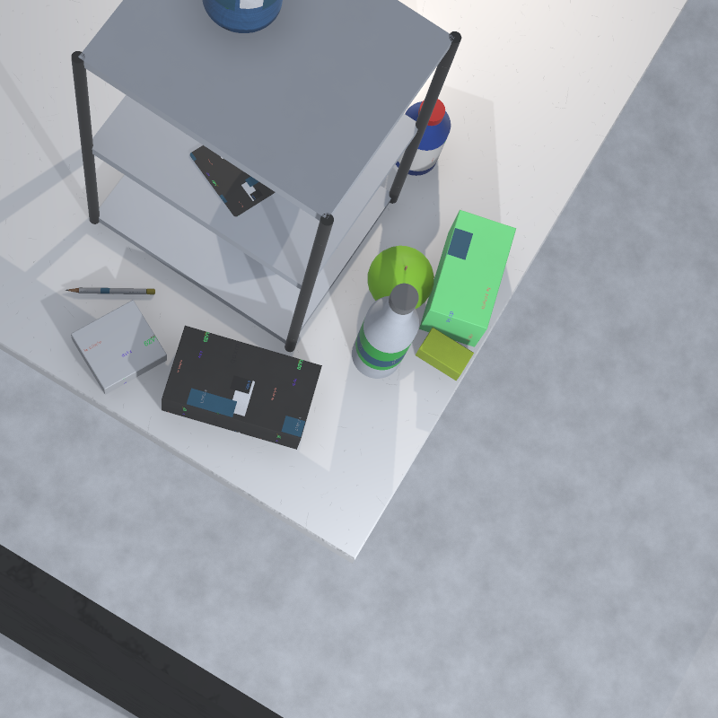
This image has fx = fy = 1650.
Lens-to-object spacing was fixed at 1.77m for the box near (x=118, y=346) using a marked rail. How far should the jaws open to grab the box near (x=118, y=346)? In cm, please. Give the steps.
Distance = 177.0 cm (from the question)
Edges: (87, 364), (150, 329)
Apparent size = √((150 − 87)² + (364 − 329)²) = 72 px
Physical size = distance × apparent size ÷ focal length = 177.0 × 72 ÷ 1650 = 7.7 cm
